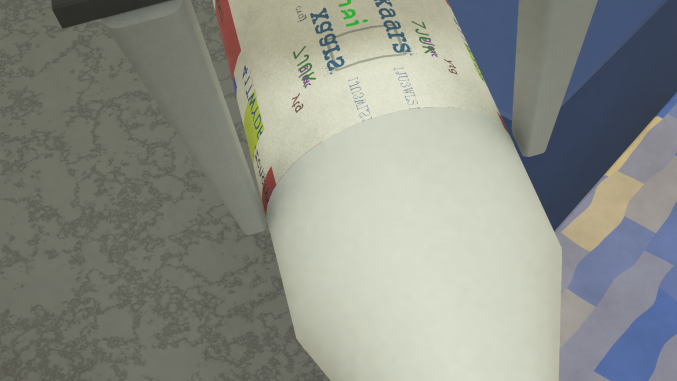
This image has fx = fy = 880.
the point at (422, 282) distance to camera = 8.2 inches.
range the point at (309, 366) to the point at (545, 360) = 55.3 inches.
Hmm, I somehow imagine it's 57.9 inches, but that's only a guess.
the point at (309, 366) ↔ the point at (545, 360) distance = 55.3 inches.
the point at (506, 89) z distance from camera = 43.6 inches.
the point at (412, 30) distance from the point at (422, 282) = 3.1 inches.
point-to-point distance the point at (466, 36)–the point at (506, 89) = 4.5 inches.
